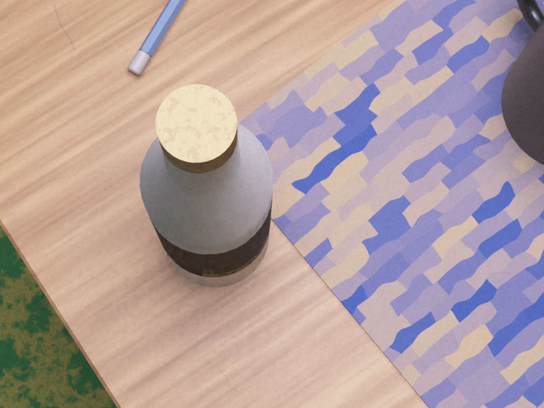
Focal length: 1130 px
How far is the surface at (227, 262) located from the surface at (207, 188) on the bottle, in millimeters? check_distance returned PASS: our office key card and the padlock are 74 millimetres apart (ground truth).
105
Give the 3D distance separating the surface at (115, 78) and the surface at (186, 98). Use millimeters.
252
